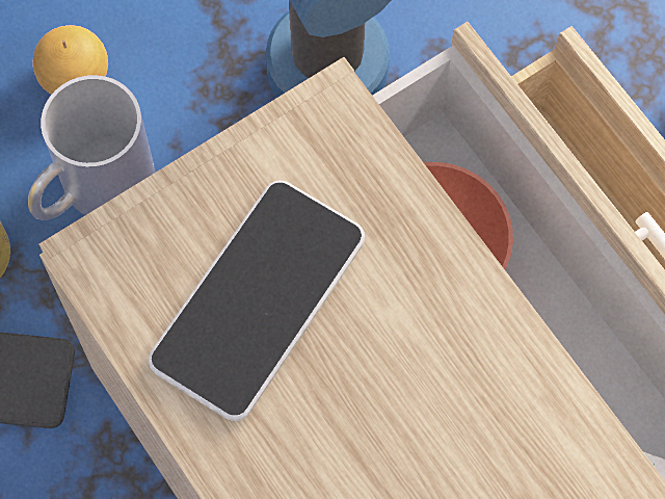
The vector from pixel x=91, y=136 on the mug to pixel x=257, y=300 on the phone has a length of 38 centimeters.
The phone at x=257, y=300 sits 109 centimeters from the camera.
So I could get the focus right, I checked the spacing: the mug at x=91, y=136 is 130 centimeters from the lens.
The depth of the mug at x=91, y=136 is 130 centimeters.
